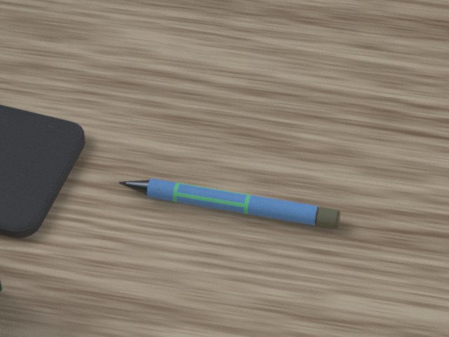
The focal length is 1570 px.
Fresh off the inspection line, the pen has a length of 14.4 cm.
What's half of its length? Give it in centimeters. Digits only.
7.2
